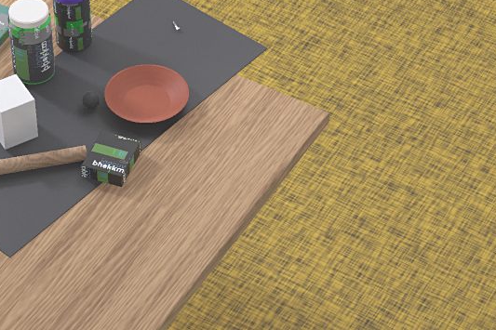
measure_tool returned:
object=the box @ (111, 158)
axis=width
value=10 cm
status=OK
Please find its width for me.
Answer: 10 cm
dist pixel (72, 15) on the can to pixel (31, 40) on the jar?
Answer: 14 cm
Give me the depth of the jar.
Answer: 364 cm
